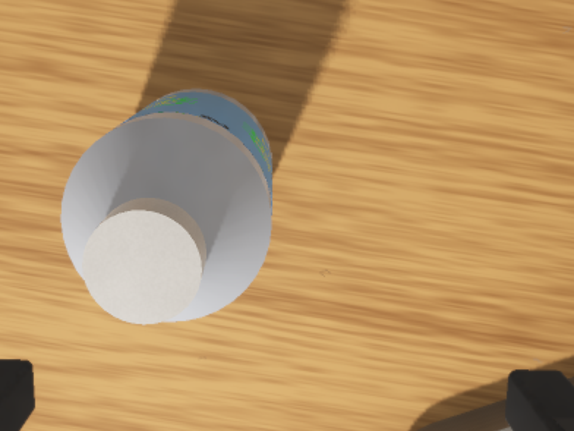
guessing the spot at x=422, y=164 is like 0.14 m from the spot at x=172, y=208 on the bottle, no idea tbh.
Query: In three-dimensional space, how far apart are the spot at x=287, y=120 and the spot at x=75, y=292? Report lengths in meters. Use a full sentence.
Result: The Euclidean distance from the spot at x=287, y=120 to the spot at x=75, y=292 measures 0.123 m.
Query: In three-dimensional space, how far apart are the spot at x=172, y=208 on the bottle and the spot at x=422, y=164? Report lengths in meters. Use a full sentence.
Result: The segment joining the spot at x=172, y=208 on the bottle and the spot at x=422, y=164 has a length of 0.158 m.
